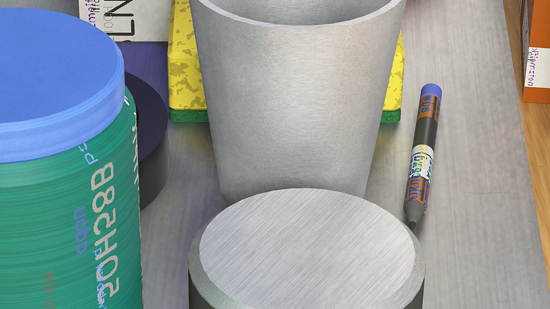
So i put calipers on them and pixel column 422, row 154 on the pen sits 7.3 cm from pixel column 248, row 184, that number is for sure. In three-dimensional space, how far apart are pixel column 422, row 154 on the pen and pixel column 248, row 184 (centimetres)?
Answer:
7.3 cm
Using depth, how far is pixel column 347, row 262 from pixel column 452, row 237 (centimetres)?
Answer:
7.6 cm
